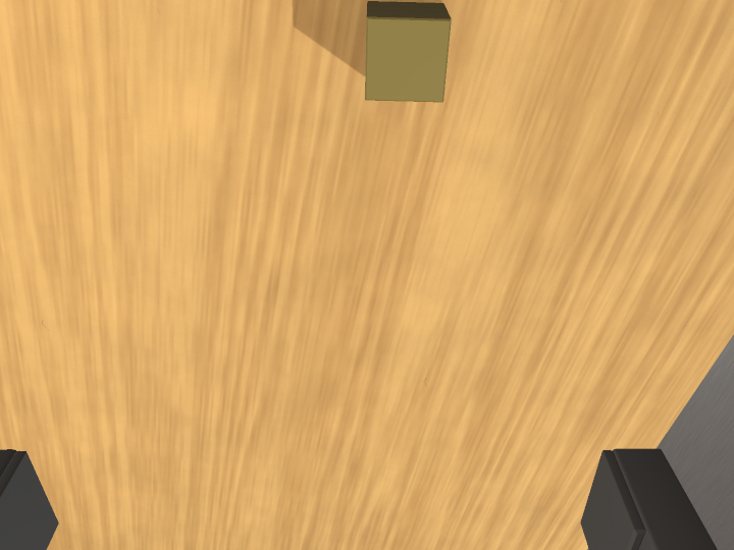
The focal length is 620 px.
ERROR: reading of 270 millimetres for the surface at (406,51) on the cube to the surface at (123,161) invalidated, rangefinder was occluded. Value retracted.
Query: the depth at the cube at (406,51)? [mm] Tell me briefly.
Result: 335 millimetres or so.
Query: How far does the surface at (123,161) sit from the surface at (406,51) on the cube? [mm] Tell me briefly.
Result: Close to 208 millimetres.
